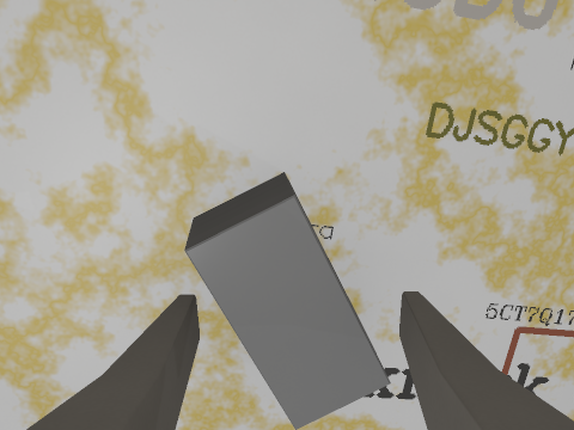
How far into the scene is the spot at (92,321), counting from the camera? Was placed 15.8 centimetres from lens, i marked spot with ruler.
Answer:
15.8 centimetres
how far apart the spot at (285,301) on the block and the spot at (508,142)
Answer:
~8.8 centimetres
